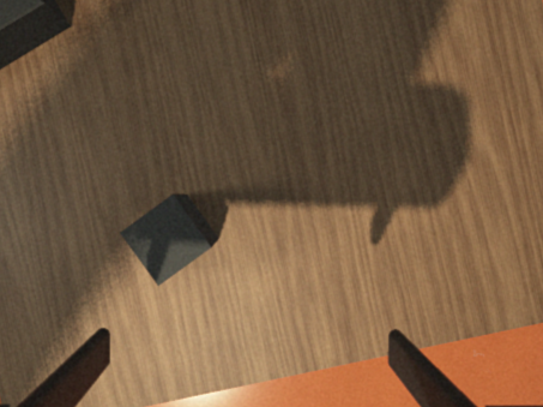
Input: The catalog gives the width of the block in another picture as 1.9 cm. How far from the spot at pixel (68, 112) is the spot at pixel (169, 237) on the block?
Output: approximately 9.5 cm
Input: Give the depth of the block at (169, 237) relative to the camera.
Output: approximately 14.3 cm
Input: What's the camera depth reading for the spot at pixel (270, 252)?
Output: approximately 17.6 cm
